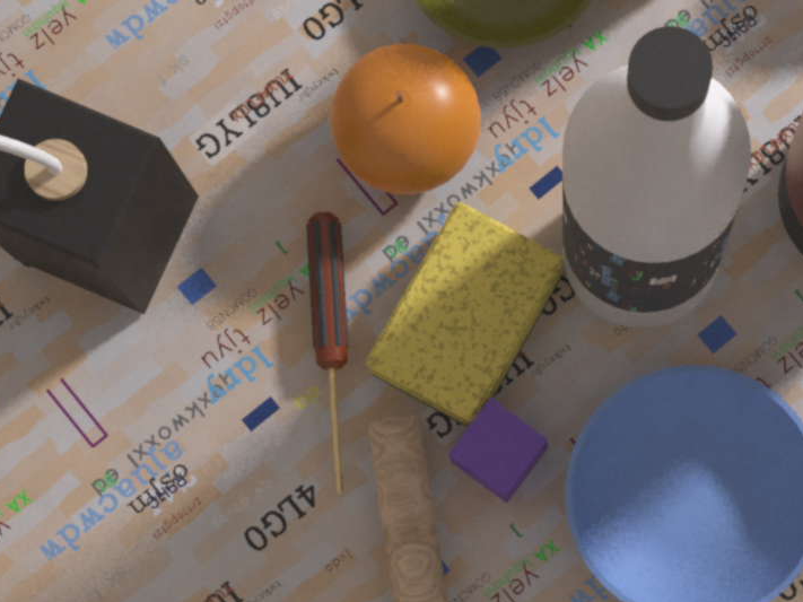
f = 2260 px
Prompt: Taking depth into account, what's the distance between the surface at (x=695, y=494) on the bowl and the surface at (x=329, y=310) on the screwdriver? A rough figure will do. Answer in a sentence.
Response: The distance from the surface at (x=695, y=494) on the bowl to the surface at (x=329, y=310) on the screwdriver is 8 inches.

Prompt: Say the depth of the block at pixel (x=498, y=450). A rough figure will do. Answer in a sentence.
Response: The camera is separated from the block at pixel (x=498, y=450) by 41 inches.

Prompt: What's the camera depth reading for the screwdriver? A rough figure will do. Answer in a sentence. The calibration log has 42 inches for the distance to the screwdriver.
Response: The camera is separated from the screwdriver by 42 inches.

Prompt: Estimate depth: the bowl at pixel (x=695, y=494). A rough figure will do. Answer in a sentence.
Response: The camera sees the bowl at pixel (x=695, y=494) at a depth of 42 inches.

